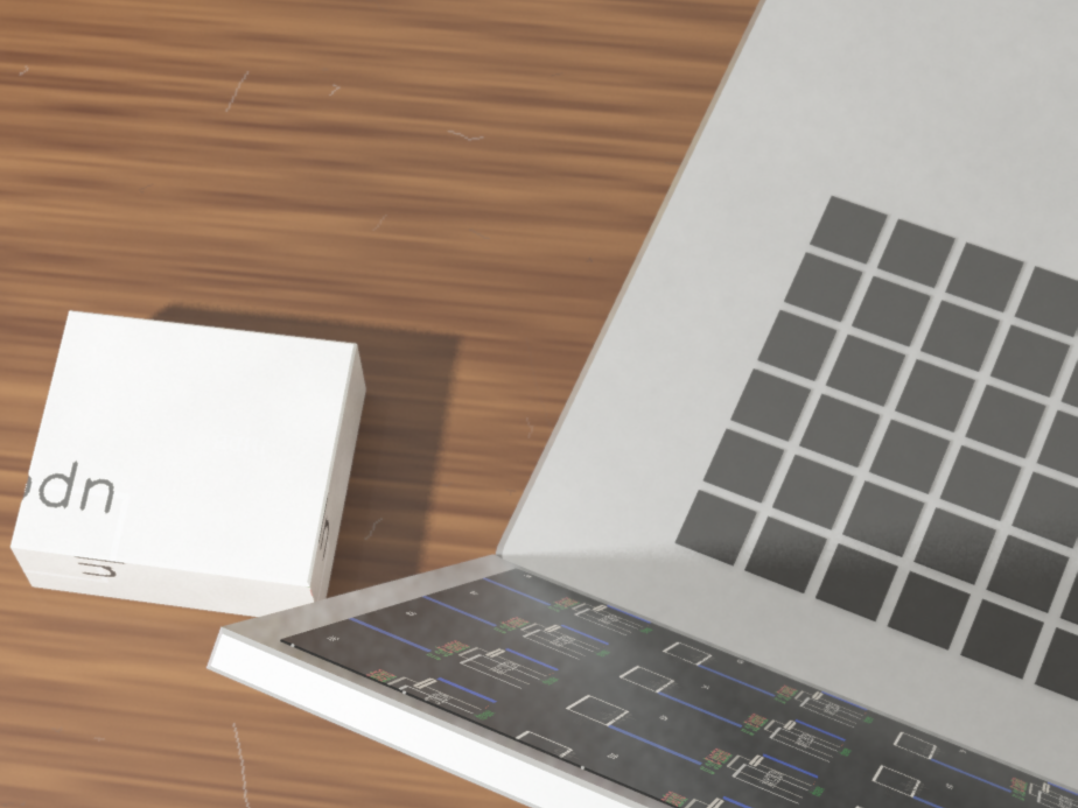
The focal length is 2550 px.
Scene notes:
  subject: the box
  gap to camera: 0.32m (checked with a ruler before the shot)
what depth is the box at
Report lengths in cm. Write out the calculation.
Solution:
Depth ≈ 32.0 cm, as given
No estimate is needed, so the answer is 32.0 cm.
